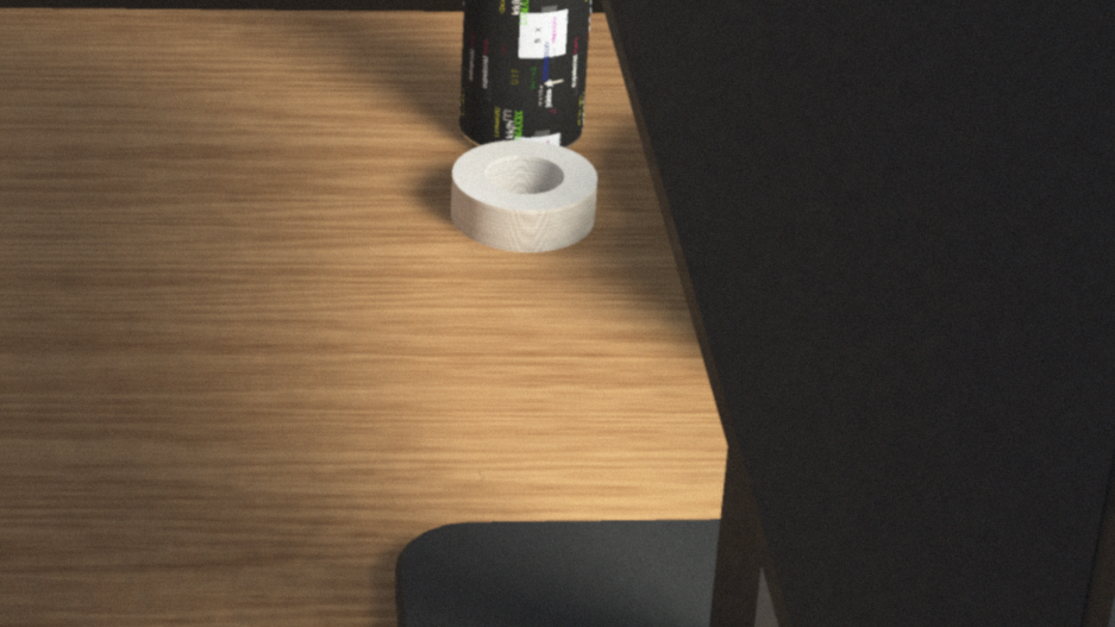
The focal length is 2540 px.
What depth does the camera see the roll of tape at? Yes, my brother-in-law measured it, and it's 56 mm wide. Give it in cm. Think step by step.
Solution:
Actual size ≈ 5.6 cm (as stated)
Edge pixels: (451, 196), (595, 196)
Size in the image = 595 - 451 = 144 px
Depth = focal length · actual size / size in the image = 2540 · 5.6 / 144 = 98.8 cm
